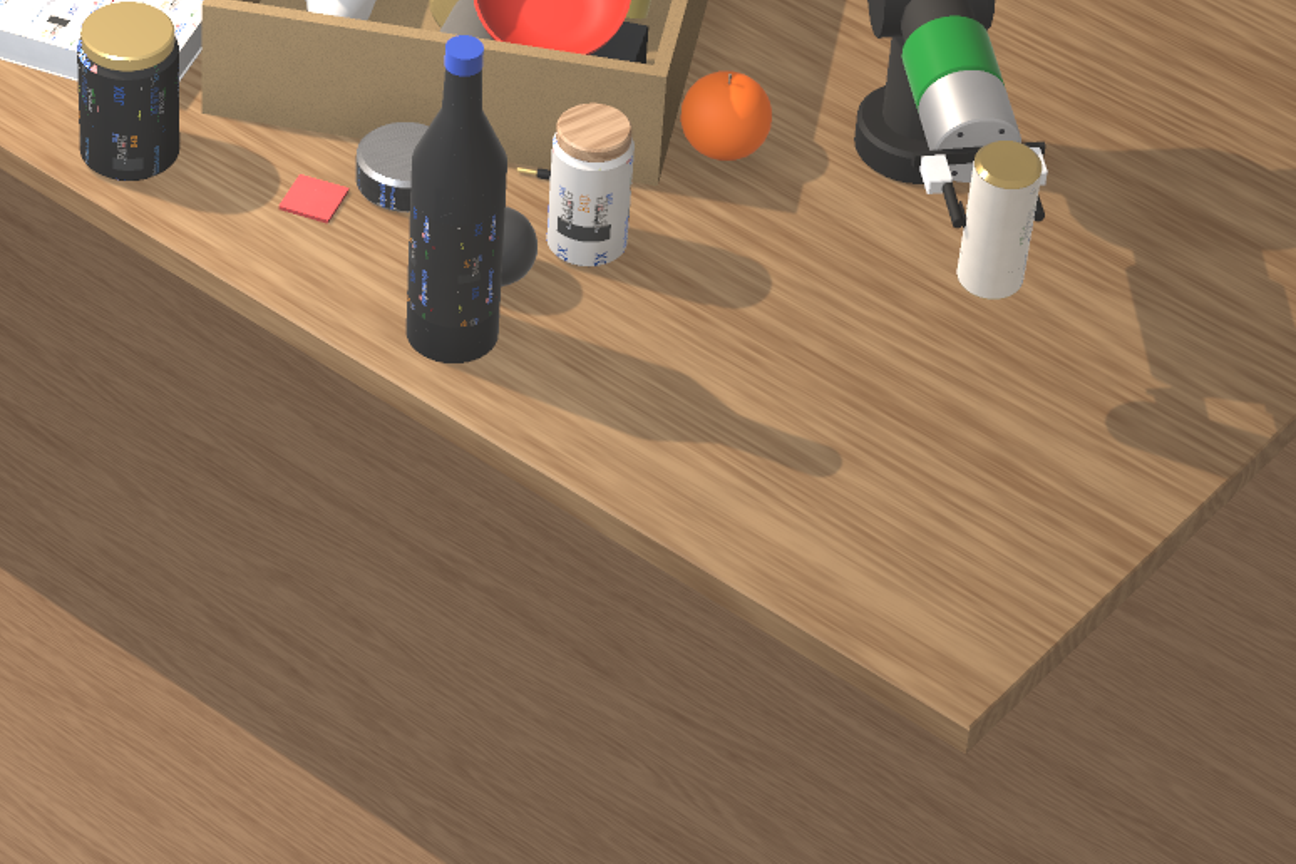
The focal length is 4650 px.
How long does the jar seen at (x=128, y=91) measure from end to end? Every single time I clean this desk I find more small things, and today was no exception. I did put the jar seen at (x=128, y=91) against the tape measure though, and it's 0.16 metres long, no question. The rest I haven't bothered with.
0.16 metres

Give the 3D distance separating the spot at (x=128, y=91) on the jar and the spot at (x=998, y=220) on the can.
0.79 metres

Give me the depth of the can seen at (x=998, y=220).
3.84 metres

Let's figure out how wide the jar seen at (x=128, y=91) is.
0.09 metres

